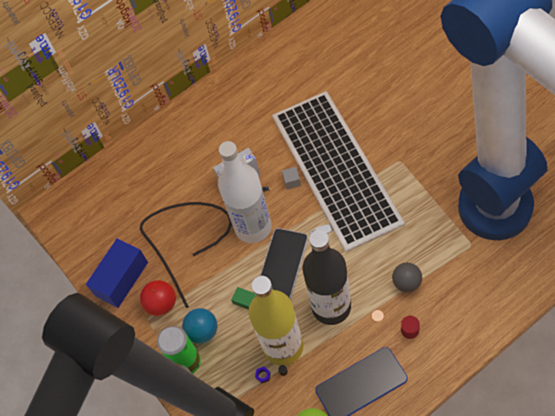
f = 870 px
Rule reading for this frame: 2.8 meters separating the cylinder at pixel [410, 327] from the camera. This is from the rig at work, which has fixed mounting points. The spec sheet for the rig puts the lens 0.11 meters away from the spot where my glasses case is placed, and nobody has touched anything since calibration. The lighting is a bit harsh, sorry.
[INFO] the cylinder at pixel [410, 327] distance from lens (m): 2.8
